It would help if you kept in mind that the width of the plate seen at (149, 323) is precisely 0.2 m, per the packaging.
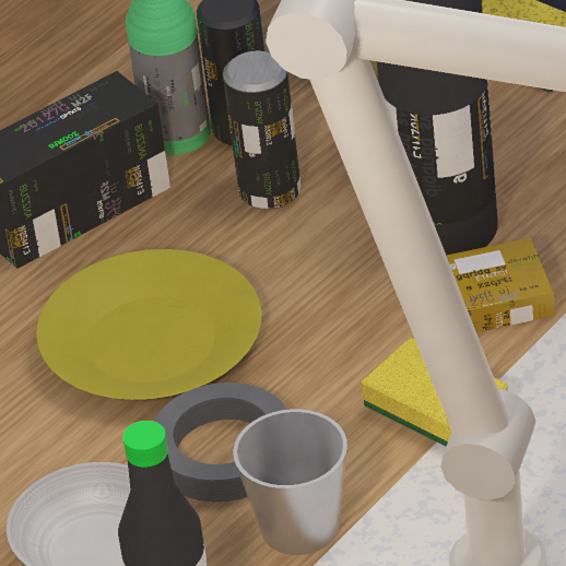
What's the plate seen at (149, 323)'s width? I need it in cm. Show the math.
Real size ≈ 20.0 cm (given)
No estimate is needed, so the answer is 20.0 cm.
